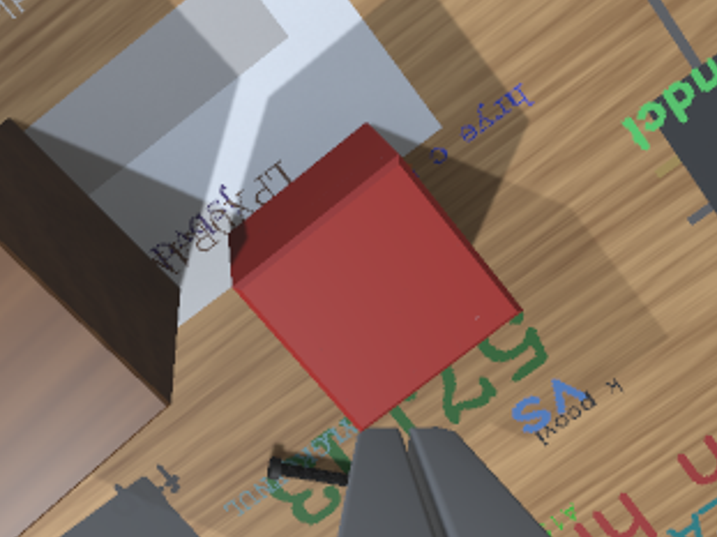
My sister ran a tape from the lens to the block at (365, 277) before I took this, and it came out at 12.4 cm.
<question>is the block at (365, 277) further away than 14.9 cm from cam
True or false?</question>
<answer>False</answer>
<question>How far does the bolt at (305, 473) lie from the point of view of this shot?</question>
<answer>Around 15.9 cm</answer>
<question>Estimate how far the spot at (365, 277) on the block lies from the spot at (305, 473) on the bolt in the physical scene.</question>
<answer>Around 4.9 cm</answer>
